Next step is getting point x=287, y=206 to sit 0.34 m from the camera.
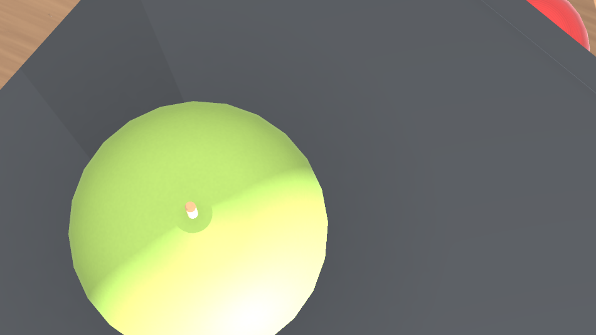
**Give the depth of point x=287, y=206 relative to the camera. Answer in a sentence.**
Seen from the camera, point x=287, y=206 lies at a depth of 0.417 m.

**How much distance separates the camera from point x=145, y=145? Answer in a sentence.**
The z-distance from the camera to point x=145, y=145 is 0.417 m.

